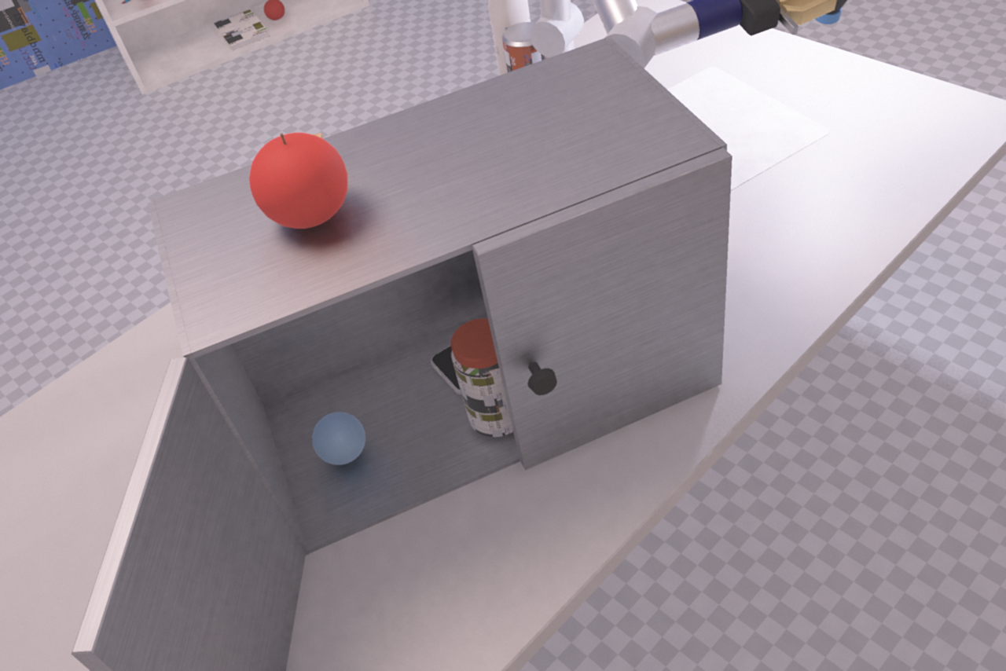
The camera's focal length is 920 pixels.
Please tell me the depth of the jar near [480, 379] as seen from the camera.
92.2 cm
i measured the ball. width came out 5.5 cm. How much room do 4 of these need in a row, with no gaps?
22 cm
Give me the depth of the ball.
96.6 cm
